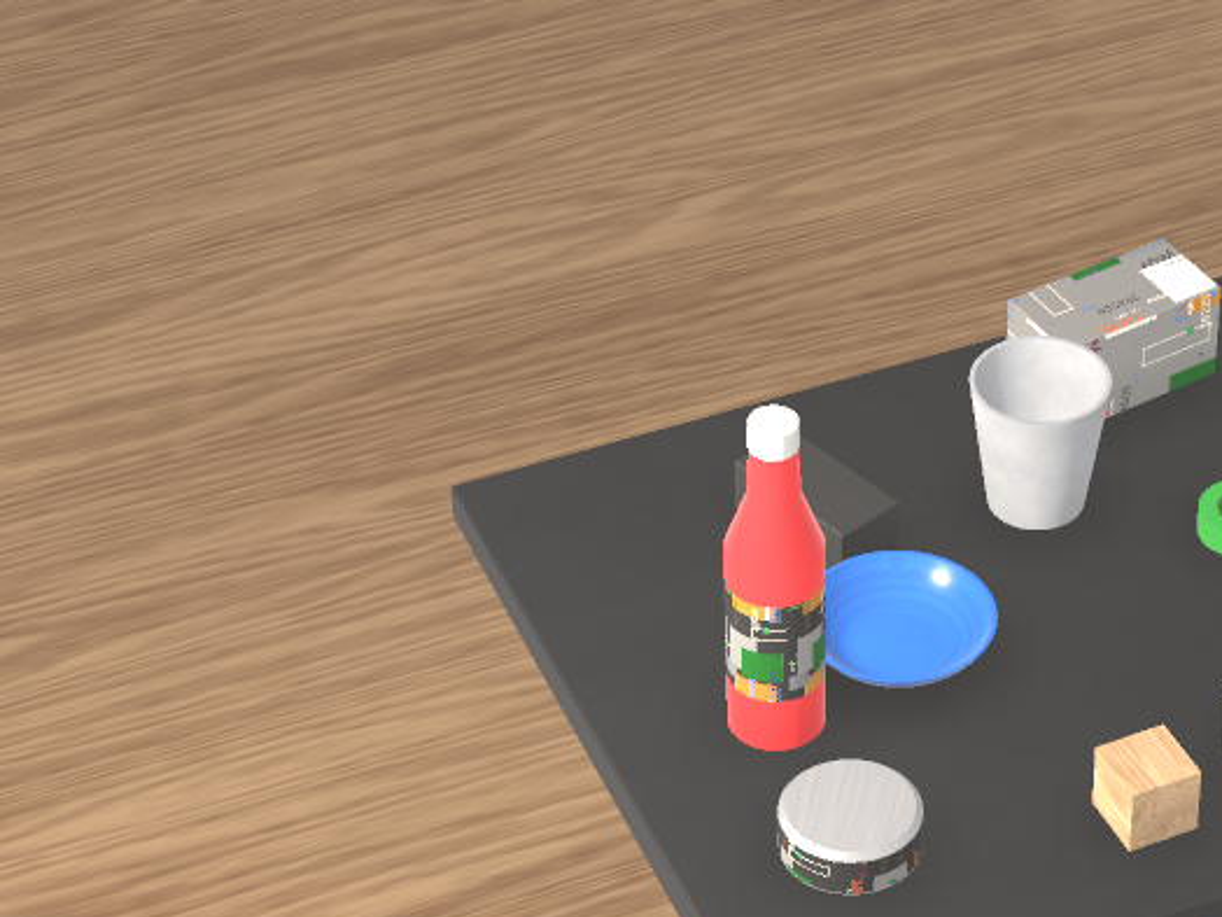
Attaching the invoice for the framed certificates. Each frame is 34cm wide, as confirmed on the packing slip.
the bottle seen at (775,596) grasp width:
6cm.
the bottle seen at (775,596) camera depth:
249cm.
